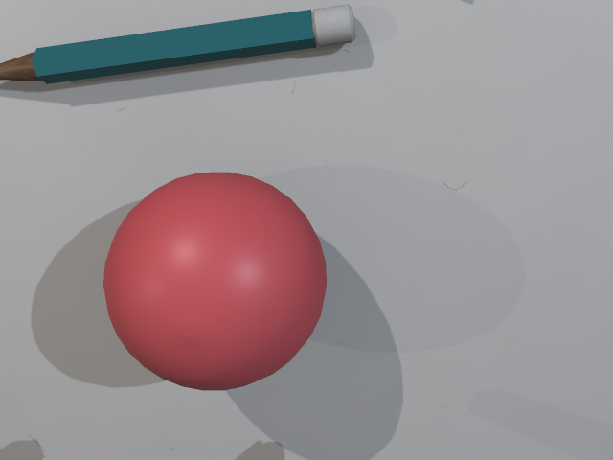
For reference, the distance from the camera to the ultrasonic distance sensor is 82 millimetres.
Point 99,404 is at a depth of 210 millimetres.
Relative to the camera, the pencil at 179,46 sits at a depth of 160 millimetres.
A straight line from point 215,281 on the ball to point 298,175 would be 57 millimetres long.
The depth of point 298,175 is 177 millimetres.
